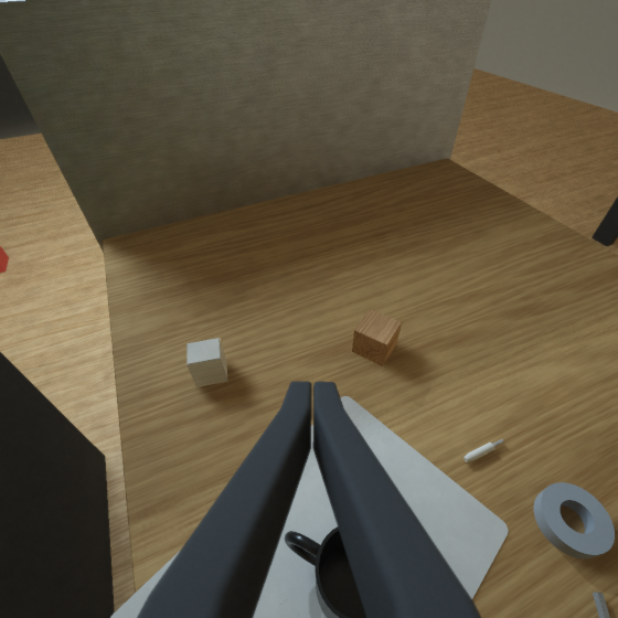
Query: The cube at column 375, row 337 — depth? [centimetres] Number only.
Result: 51.6
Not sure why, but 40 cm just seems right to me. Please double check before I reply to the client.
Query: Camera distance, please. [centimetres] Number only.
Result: 51.6
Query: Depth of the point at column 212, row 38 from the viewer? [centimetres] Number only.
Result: 64.2
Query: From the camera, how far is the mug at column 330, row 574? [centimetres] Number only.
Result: 36.2
